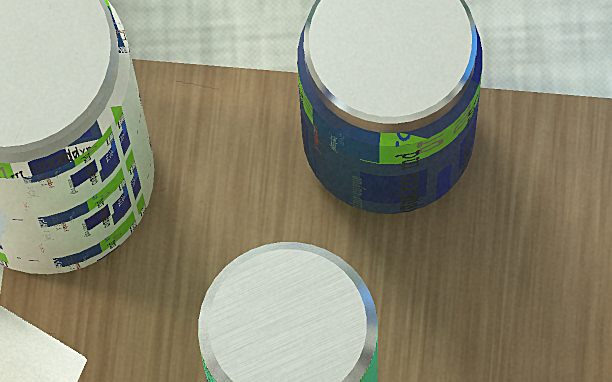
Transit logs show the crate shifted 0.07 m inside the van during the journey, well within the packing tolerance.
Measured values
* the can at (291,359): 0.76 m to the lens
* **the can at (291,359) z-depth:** 0.76 m.
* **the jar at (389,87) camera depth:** 0.79 m.
